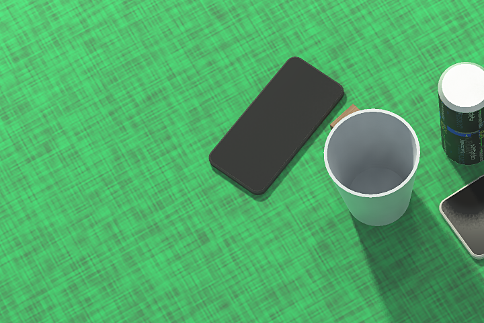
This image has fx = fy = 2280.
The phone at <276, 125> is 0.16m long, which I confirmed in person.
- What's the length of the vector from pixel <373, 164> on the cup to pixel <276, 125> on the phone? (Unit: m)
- Straight line: 0.12m.
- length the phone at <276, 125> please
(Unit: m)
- 0.16m.
